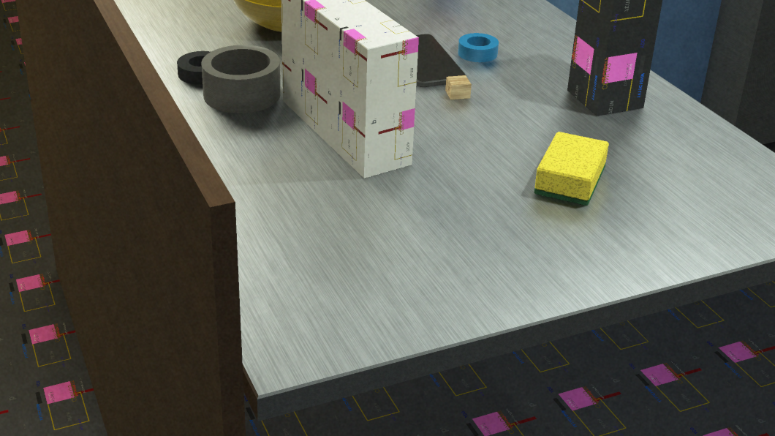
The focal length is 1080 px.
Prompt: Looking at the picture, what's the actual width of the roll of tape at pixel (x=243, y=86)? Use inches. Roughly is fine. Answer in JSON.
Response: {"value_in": 4}

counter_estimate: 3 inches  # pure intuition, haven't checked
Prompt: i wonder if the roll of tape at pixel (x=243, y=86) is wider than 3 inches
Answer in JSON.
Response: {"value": true}

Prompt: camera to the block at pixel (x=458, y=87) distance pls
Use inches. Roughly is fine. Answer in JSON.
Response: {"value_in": 54}

